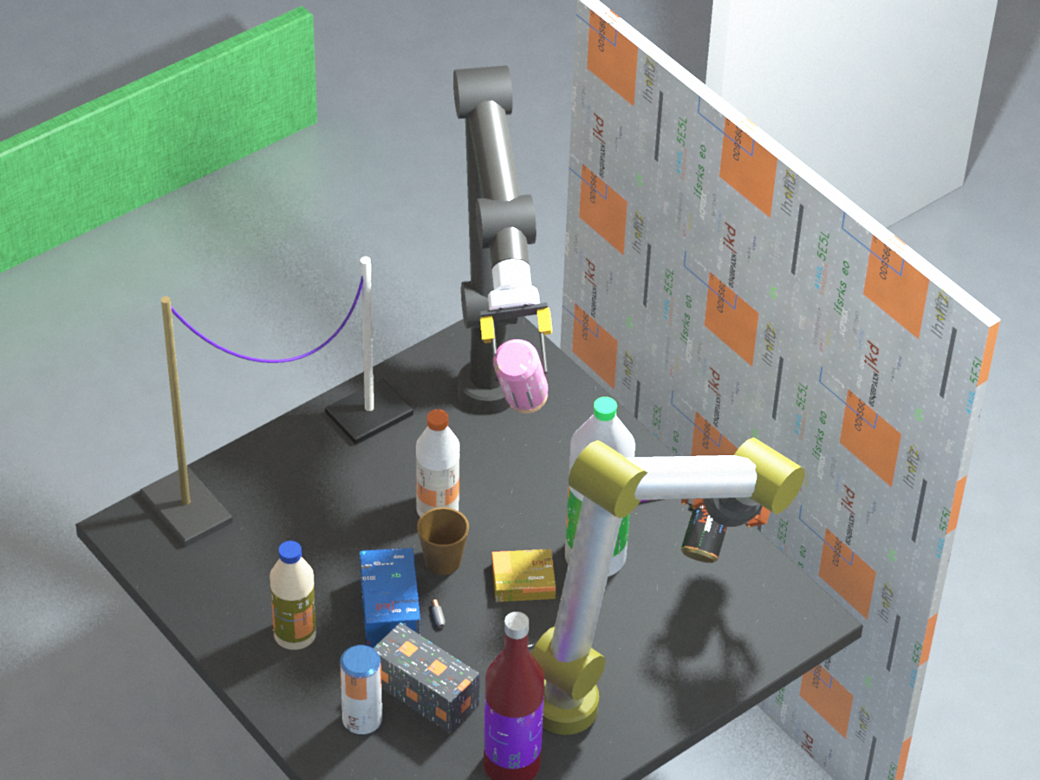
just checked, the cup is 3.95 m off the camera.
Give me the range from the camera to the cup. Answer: 3.95 m.
